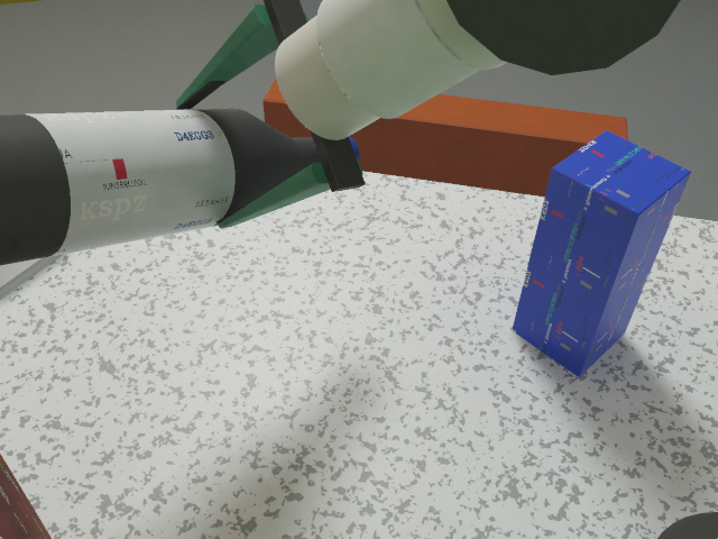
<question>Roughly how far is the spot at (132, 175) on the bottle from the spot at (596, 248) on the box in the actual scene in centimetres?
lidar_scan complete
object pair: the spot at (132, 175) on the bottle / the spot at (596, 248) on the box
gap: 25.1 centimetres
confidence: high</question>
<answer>25.1</answer>
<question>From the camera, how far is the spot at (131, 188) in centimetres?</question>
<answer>30.8</answer>
